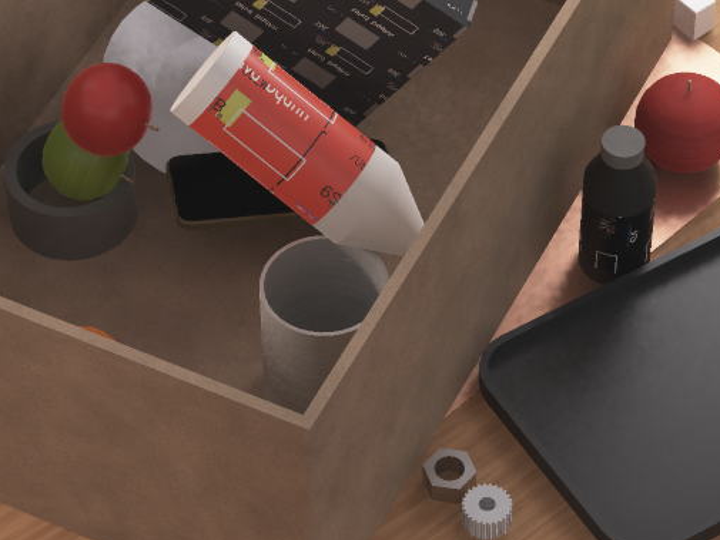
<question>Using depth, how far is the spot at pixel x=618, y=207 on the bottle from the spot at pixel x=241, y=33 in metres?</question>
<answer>roughly 0.3 m</answer>
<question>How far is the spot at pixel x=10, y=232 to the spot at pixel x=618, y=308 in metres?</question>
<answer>Somewhere around 0.44 m.</answer>
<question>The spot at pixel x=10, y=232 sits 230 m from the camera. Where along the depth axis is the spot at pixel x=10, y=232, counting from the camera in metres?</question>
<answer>Roughly 2.37 m. The 230 m figure must have the wrong number or unit.</answer>
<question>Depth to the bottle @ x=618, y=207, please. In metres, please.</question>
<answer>I'd say 2.27 m.</answer>
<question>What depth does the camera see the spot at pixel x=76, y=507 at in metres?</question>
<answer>It's 2.18 m away.</answer>
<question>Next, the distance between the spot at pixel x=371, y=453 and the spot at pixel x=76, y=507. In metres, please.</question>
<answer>Somewhere around 0.21 m.</answer>
